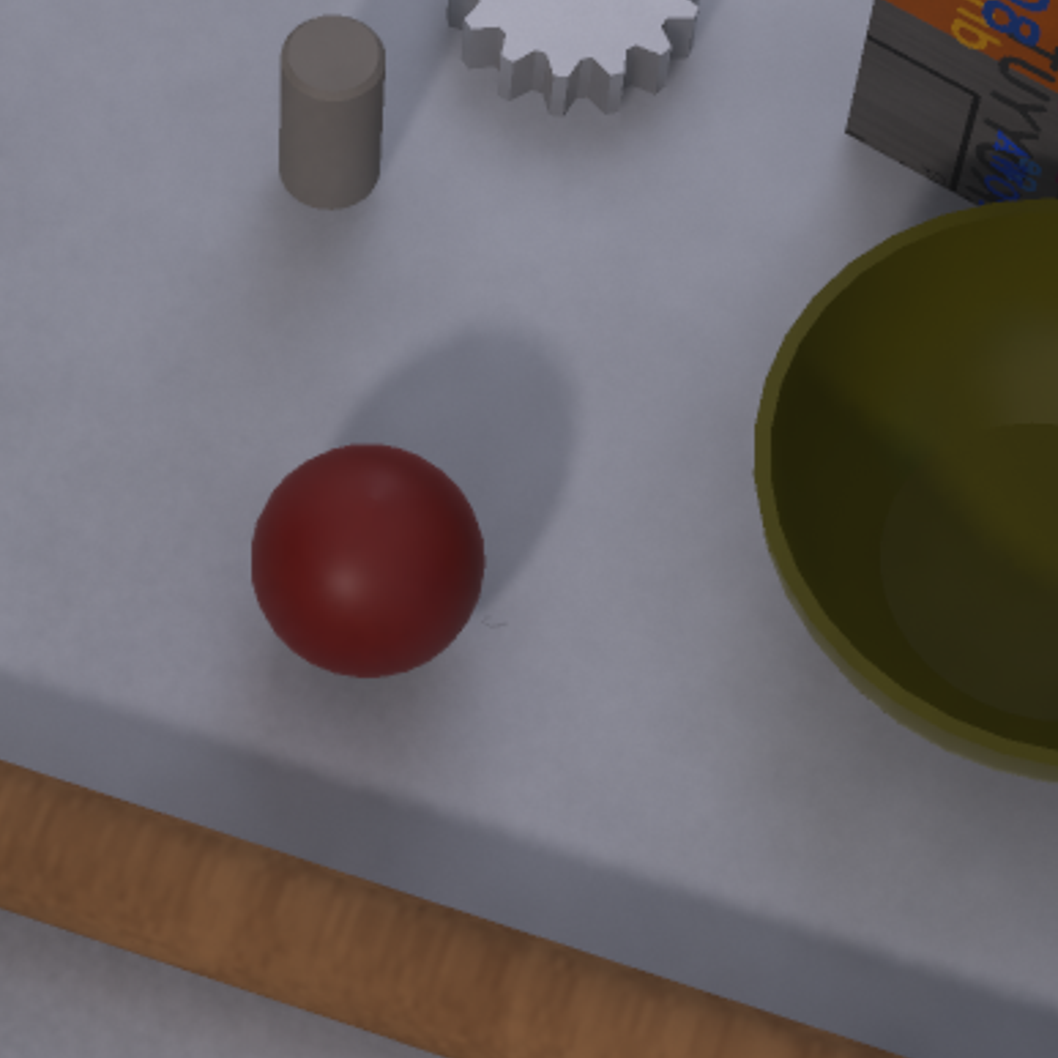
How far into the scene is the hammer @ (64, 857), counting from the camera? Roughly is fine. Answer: Roughly 73 cm from the viewpoint.
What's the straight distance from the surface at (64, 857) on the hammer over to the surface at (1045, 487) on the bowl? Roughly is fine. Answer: Estimated: 20 cm.
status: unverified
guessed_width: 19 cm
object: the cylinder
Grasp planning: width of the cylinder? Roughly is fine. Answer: 2 cm, roughly.
